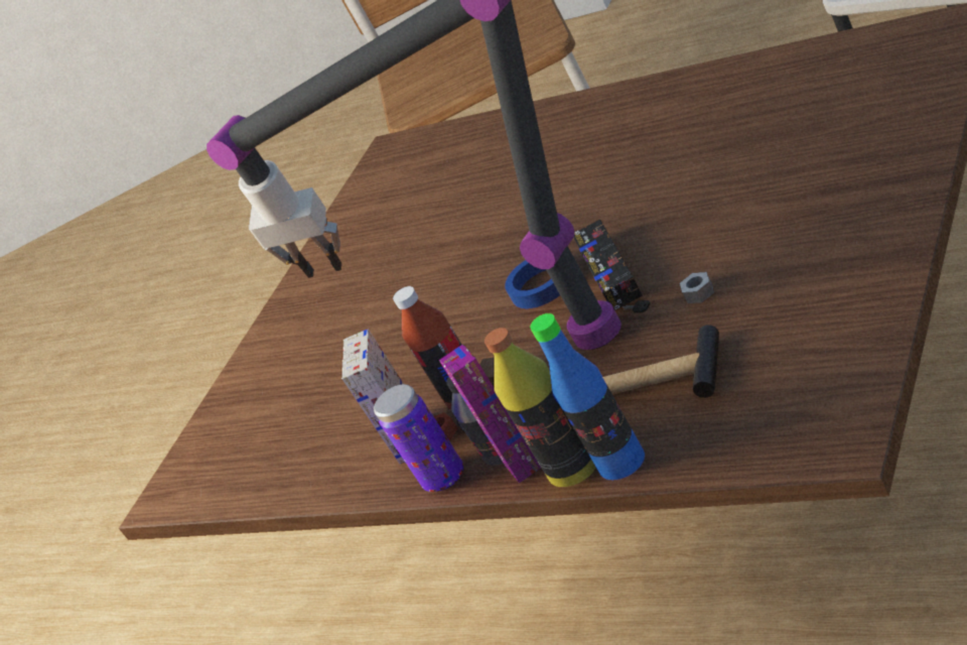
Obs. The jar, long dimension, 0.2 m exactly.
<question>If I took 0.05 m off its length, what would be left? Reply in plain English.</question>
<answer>That comes to 0.15 m.</answer>
